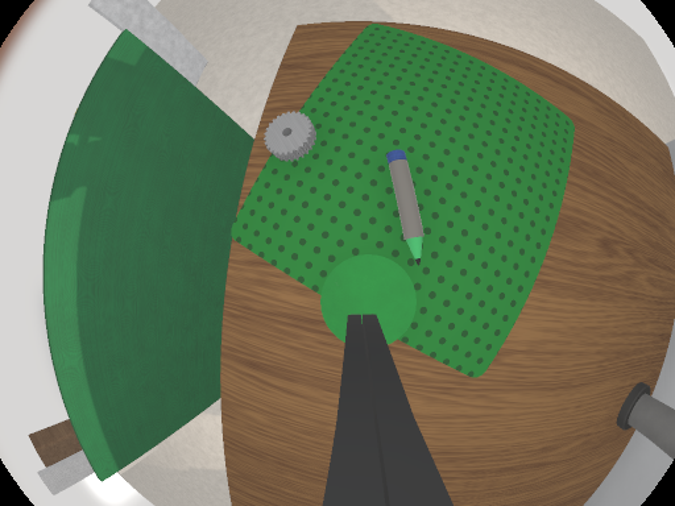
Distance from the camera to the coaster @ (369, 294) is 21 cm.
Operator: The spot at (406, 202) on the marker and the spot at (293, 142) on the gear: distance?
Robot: 11.8 cm.
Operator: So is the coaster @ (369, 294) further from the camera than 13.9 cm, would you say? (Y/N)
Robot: Y.
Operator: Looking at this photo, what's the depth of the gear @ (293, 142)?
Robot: 21.4 cm.
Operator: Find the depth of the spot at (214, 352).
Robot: 67.7 cm.
